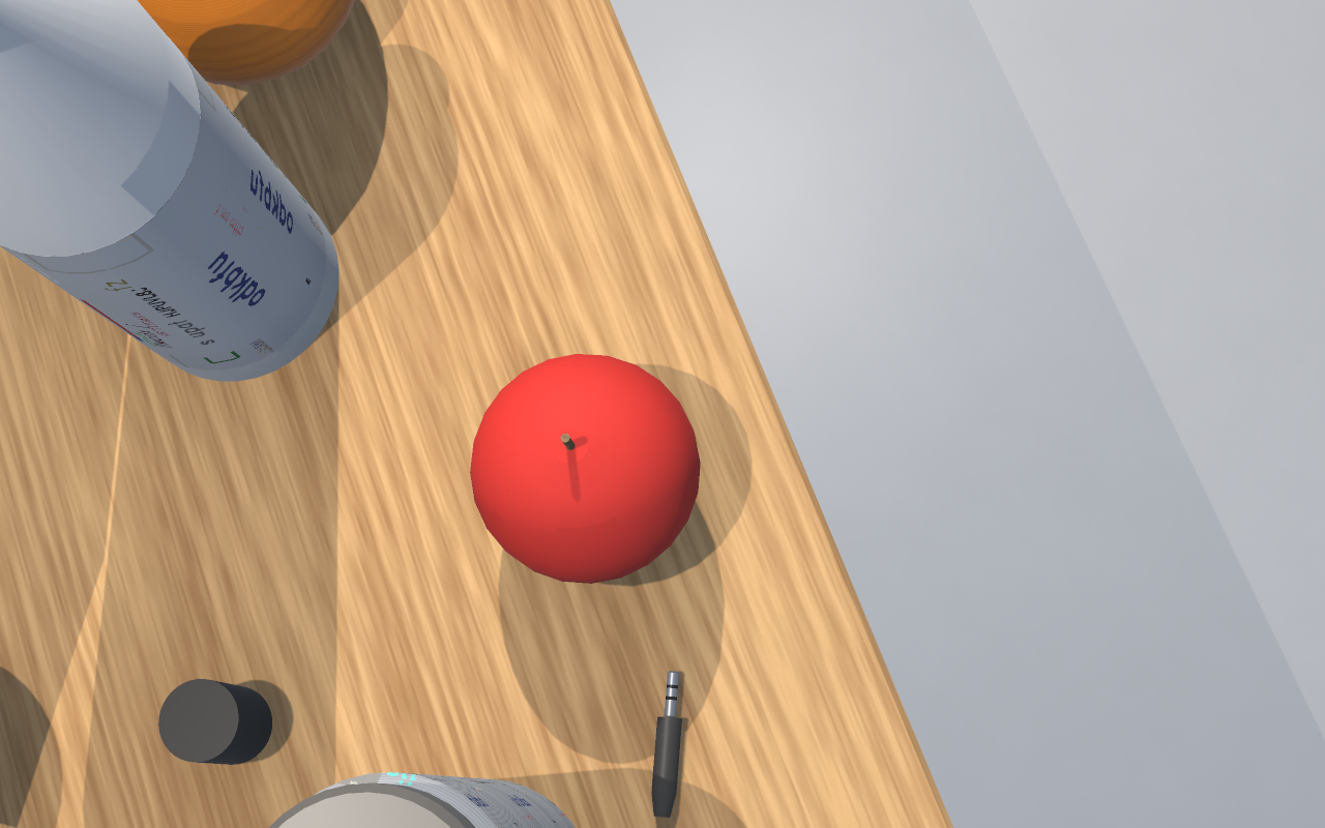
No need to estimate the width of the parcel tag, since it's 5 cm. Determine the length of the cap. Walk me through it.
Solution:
Distance from the camera ≈ 49.1 cm
Edges: (159, 717), (271, 725)
Apparent span = sqrt((271 - 159)^2 + (725 - 717)^2) = 112 px
Focal length ≈ 1630 px
True span = distance from the camera * apparent span / focal length = 49.1 * 112 / 1630 = 3.4 cm
